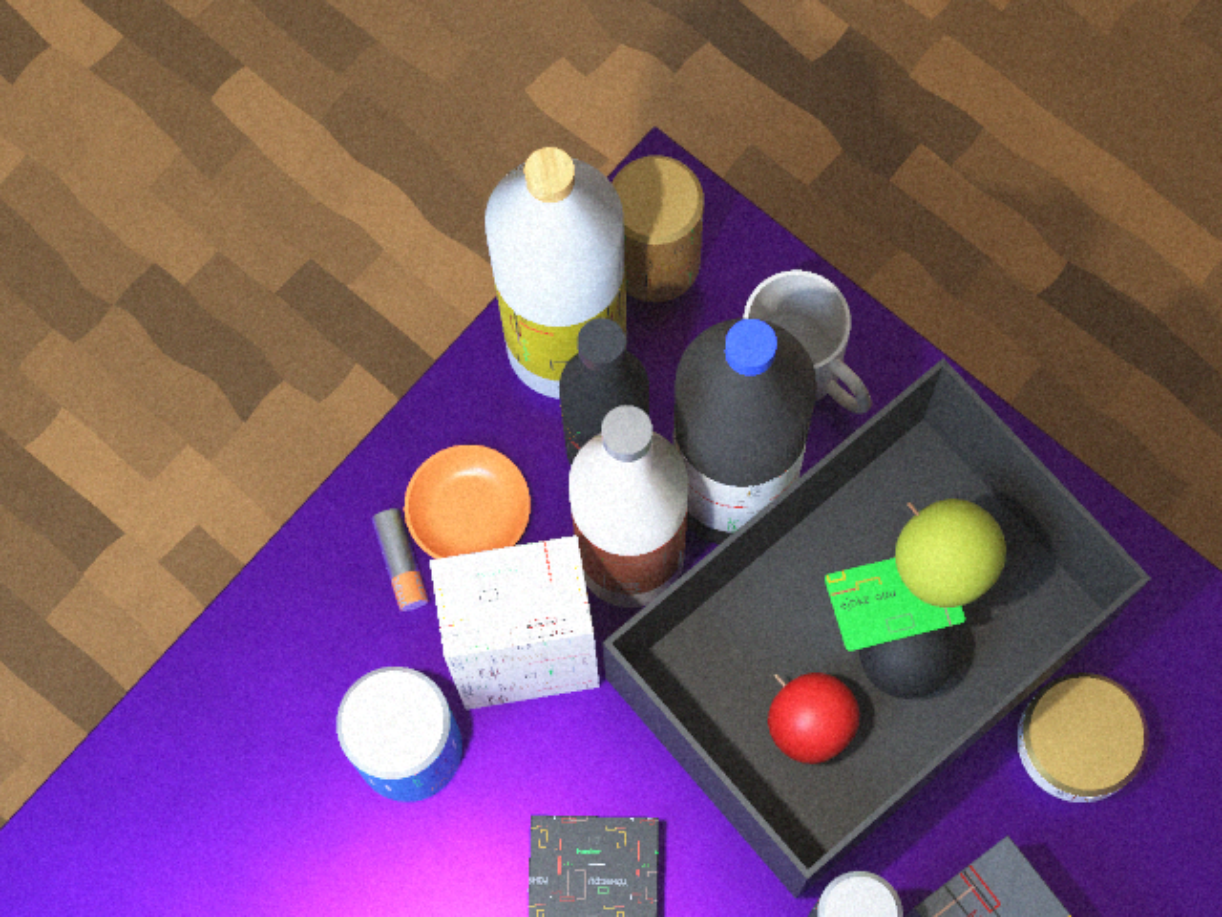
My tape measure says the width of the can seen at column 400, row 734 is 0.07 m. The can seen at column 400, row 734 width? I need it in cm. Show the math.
True span ≈ 7.0 cm (your figure)
There's nothing to calculate: the width is 7.0 cm.
